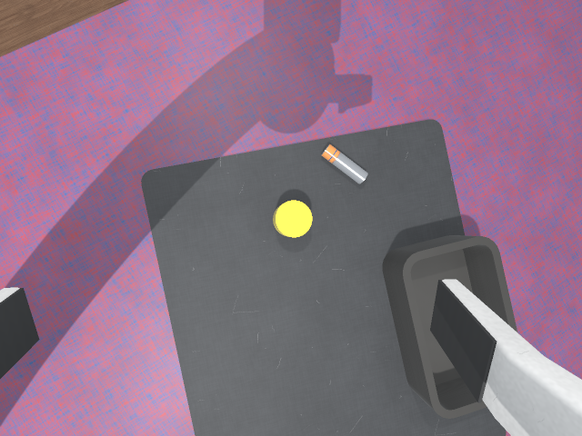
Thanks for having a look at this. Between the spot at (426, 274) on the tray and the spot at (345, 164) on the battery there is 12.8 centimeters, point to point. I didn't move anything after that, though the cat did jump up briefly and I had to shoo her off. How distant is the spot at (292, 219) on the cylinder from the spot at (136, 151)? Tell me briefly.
14.4 centimeters

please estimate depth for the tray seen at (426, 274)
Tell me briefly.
It's 30.9 centimeters away.

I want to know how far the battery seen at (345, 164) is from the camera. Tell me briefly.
That's 29.1 centimeters.

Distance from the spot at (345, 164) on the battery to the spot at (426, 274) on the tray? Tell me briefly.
It comes to 12.8 centimeters.

